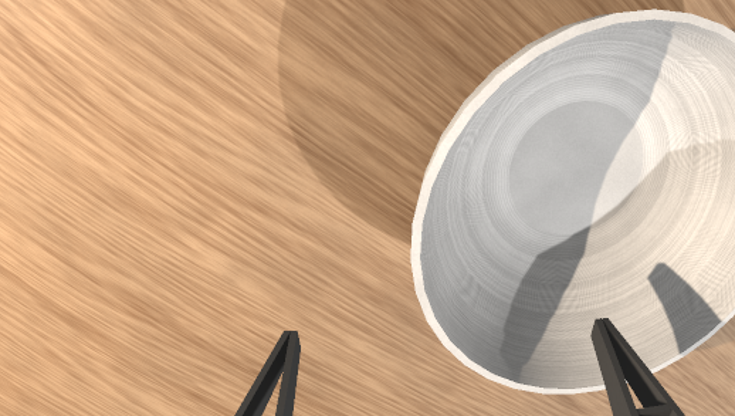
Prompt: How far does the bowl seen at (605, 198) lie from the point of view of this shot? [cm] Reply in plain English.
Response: It's 23.7 cm away.

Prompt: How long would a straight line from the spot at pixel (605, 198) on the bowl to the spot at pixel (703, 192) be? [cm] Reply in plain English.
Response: Approximately 4.3 cm.

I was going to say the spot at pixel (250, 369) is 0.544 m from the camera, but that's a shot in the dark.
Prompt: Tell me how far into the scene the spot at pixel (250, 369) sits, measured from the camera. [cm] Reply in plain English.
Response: About 27.7 cm.

